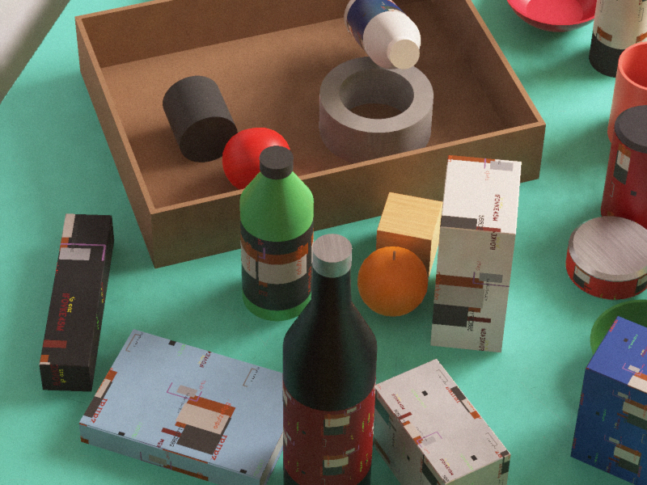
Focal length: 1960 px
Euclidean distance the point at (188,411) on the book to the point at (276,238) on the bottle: 0.17 m.
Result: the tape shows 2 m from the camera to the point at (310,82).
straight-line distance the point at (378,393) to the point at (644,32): 0.56 m.
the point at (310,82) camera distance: 2 m.
